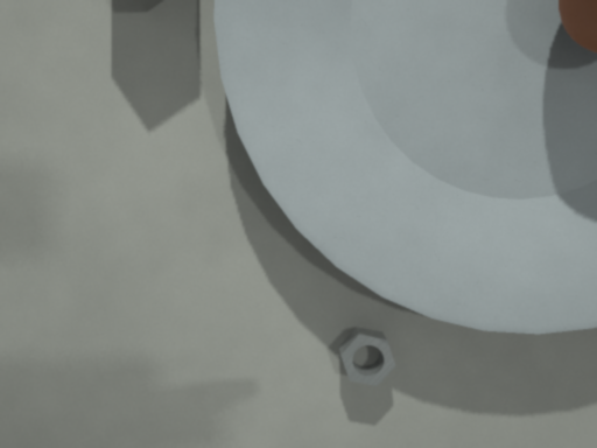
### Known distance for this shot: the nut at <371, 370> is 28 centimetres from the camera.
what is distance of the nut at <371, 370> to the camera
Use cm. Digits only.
28

